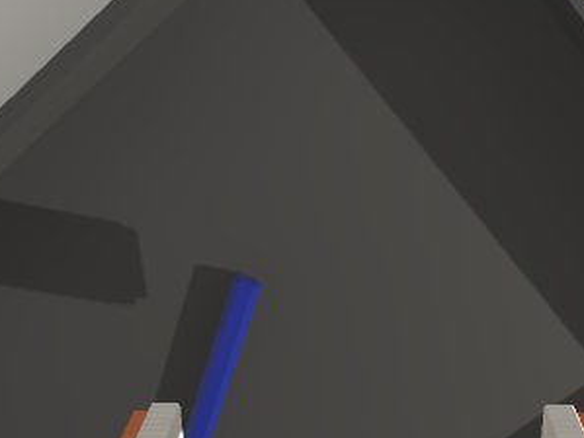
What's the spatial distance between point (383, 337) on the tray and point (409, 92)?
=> Between point (383, 337) on the tray and point (409, 92), the distance is 5.9 cm.
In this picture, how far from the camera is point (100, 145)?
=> The distance between the lens and point (100, 145) is 20.7 cm.
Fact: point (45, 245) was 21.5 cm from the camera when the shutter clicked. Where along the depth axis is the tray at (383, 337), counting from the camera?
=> The depth of the tray at (383, 337) is 21.1 cm.
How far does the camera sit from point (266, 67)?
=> The z-distance from the camera to point (266, 67) is 19.8 cm.
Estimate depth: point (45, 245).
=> Point (45, 245) has a depth from the camera of 21.5 cm.
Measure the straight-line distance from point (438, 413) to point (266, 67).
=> The straight-line distance between point (438, 413) and point (266, 67) is 9.4 cm.
